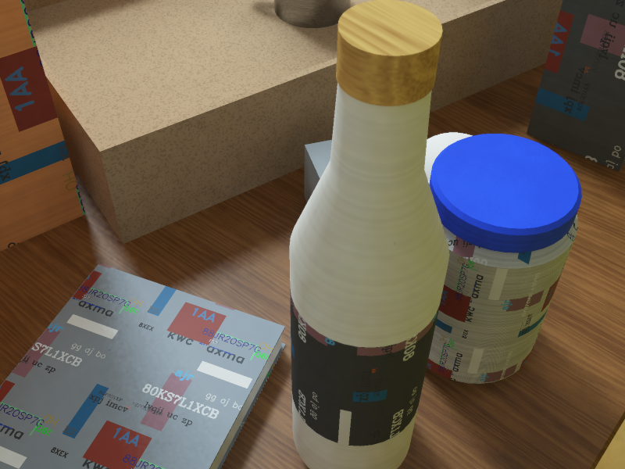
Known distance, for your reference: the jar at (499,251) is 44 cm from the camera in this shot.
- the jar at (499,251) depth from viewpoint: 44 cm
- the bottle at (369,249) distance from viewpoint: 34 cm
